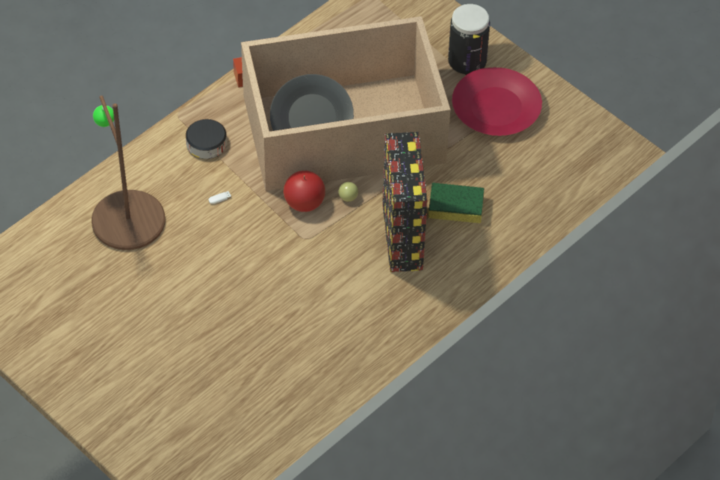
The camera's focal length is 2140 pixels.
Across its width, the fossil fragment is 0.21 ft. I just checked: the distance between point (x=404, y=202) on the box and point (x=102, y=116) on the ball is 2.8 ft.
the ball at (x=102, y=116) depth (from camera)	18.8 ft
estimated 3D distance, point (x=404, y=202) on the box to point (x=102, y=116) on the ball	2.8 ft
